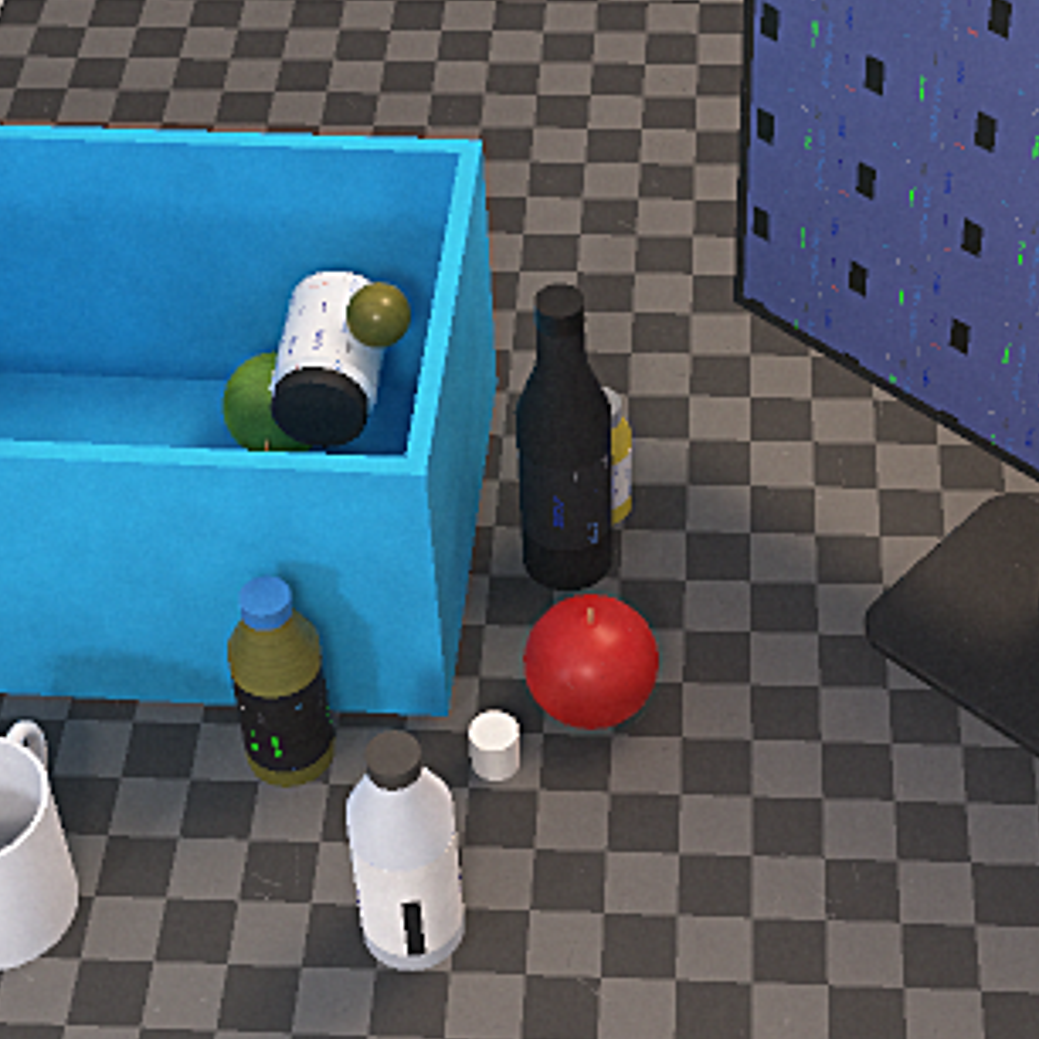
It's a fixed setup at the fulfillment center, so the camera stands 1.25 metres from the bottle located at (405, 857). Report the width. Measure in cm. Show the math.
Depth: about 125.0 cm (given)
Edge pixels: (353, 855), (455, 845)
Span in pixels = sqrt((455 - 353)^2 + (855 - 845)^2) = 102 px
Focal length: about 2420 px
Physical span = depth * span in pixels / focal length = 125.0 * 102 / 2420 = 5.3 cm
